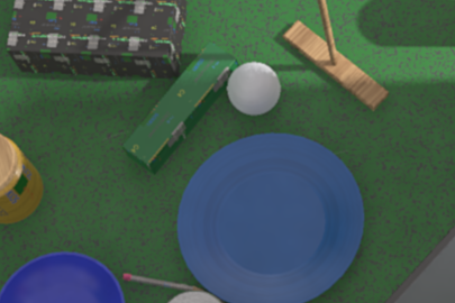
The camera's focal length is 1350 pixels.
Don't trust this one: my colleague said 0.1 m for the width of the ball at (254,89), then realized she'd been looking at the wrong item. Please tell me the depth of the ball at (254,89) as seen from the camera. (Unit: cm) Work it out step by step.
True size ≈ 6.6 cm
Edge pixels: (235, 70), (272, 107)
Size in the image = √((272 - 235)² + (107 - 70)²) = 52 px
Distance = focal length · true size / size in the image = 1350 · 6.6 / 52 = 171.3 cm
